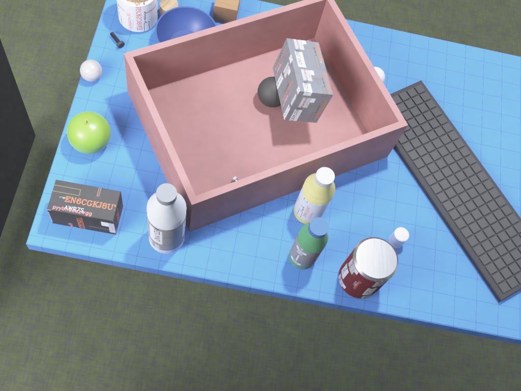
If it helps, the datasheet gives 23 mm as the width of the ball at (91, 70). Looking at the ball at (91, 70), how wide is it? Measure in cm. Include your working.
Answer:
Actual size = 2.3 cm, as given
So the width is 2.3 cm.
